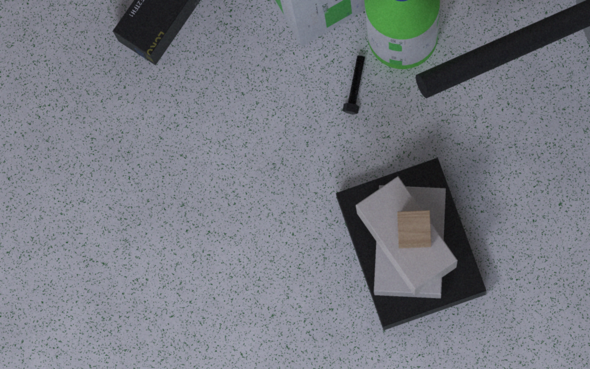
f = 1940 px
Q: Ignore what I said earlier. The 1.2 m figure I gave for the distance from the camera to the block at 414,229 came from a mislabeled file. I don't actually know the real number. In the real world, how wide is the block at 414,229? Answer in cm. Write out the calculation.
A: Depth ≈ 159.9 cm
Edges: (398, 230), (430, 228)
Apparent size = sqrt((430 - 398)^2 + (230 - 228)^2) = 32 px
Actual size = depth * apparent size / focal length = 159.9 * 32 / 1940 = 2.6 cm
